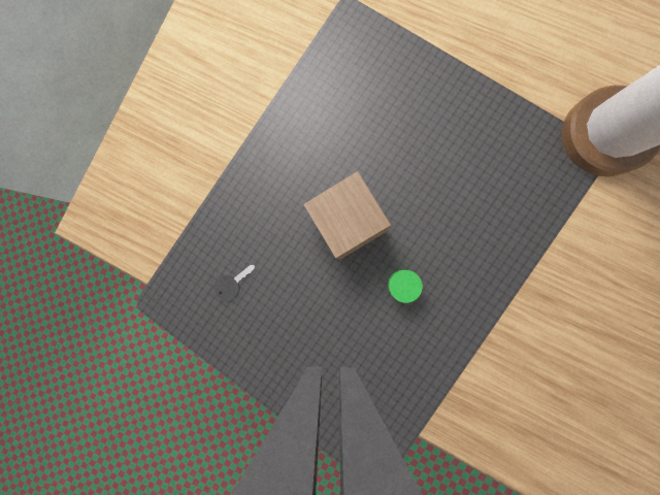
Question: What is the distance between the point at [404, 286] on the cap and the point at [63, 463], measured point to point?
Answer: 1367 millimeters.

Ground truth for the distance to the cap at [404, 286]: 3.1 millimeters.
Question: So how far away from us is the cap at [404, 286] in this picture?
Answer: 3.1 millimeters can't be right. It looks like about 377 millimeters.

